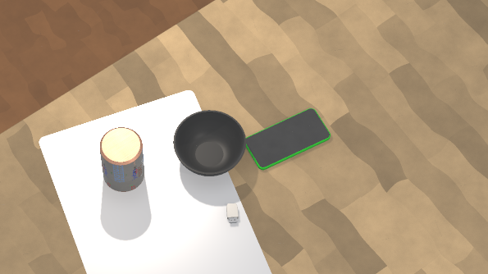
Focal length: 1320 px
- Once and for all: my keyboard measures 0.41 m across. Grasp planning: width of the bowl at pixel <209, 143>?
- 0.13 m
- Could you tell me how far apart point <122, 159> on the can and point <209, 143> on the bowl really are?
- 0.2 m
